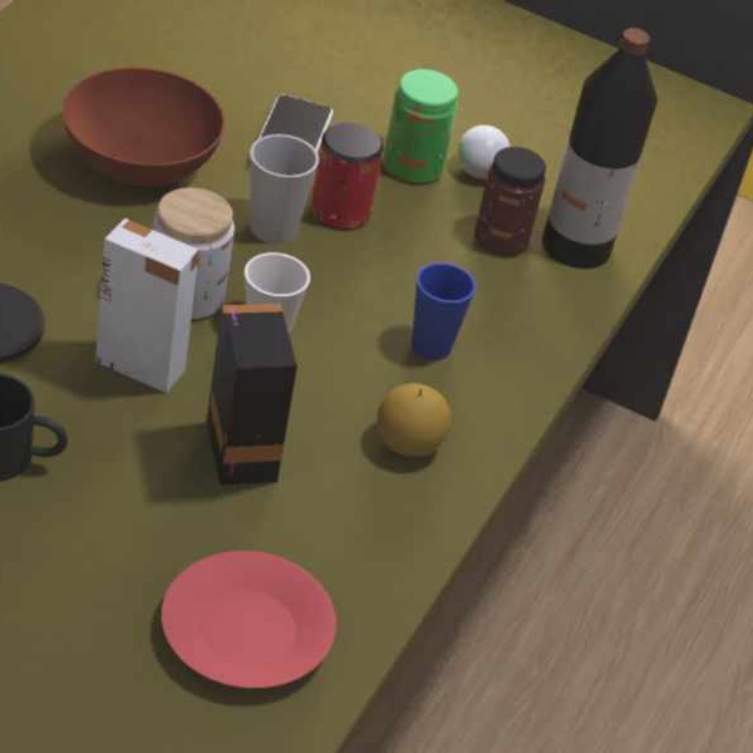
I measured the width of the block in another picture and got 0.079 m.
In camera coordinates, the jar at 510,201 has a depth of 2.33 m.
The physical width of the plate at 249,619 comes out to 0.17 m.
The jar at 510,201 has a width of 0.07 m.
